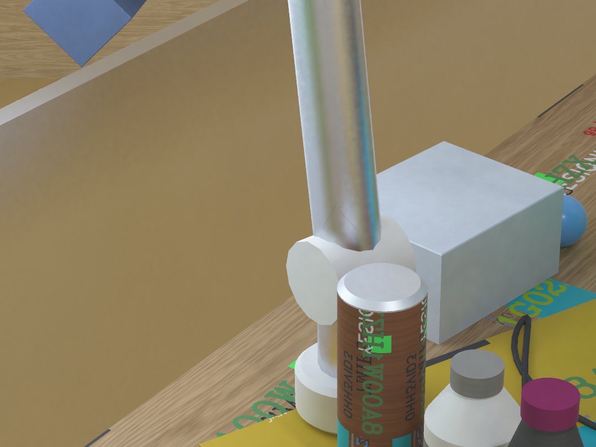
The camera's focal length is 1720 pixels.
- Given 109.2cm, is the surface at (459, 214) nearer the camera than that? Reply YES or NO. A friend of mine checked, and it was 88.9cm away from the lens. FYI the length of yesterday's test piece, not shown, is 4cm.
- YES
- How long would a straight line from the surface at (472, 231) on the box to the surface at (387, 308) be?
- Roughly 16.1cm
